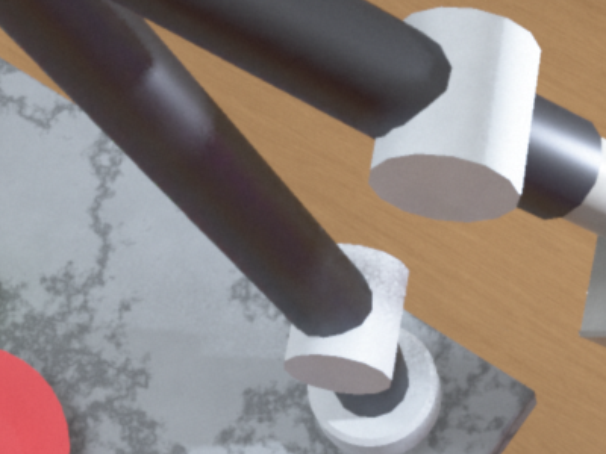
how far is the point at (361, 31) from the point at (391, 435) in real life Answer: Around 49.8 cm.
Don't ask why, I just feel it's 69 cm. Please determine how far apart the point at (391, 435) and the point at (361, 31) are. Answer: Around 49.8 cm.
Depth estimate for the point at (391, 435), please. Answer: Around 120.7 cm.
